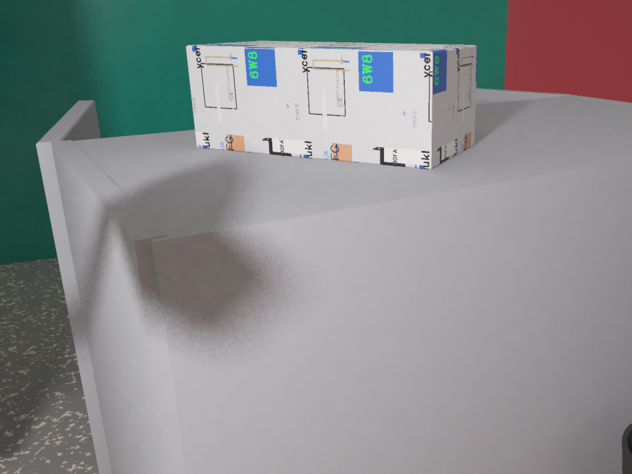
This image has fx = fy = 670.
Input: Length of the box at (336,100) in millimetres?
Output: Roughly 160 mm.
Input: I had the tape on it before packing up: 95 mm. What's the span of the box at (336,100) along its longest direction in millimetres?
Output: 95 mm.
